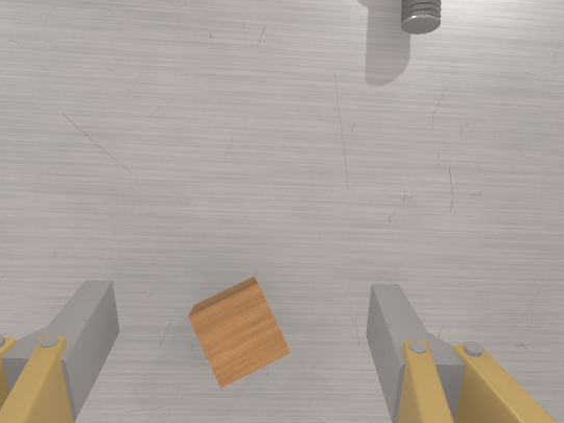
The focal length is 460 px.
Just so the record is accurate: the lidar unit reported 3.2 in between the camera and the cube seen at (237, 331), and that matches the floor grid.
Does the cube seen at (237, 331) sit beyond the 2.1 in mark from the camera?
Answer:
yes
